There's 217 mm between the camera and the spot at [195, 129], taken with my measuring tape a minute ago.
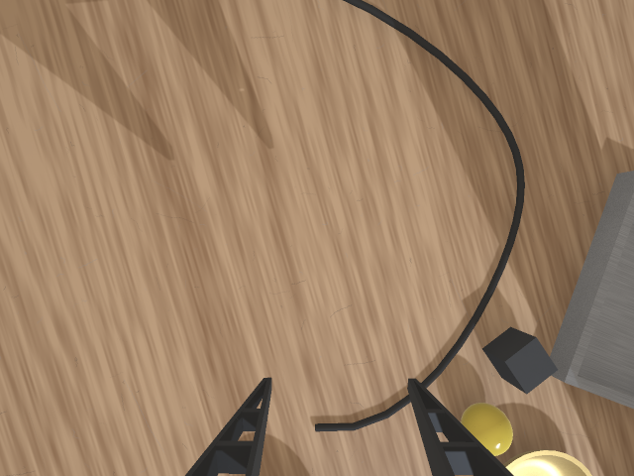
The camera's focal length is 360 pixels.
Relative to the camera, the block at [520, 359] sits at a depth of 212 mm.
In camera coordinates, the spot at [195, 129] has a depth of 217 mm.
